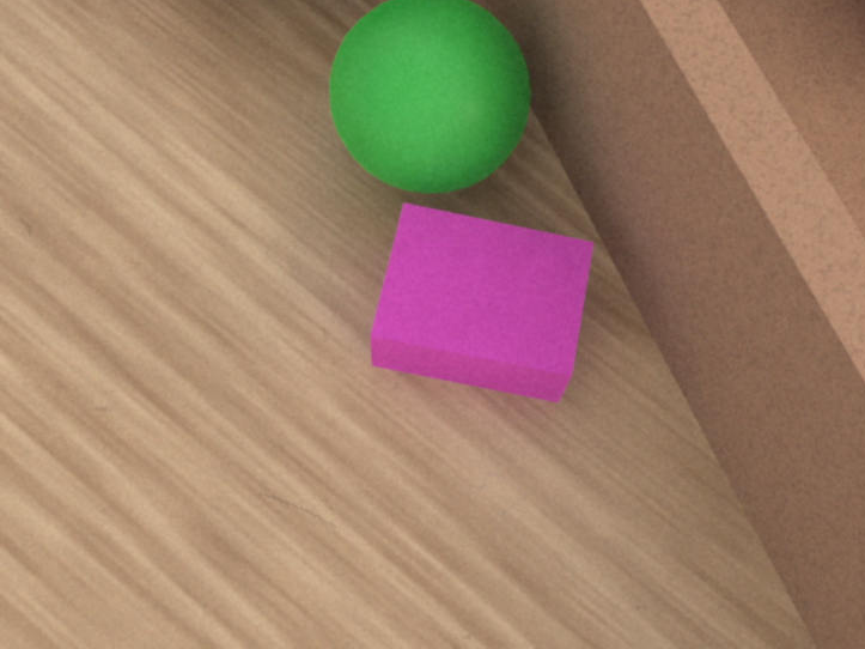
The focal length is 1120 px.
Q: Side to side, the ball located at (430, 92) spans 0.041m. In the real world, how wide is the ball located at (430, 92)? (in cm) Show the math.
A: True size ~ 4.1 cm (from the question)
Answer: 4.1 cm
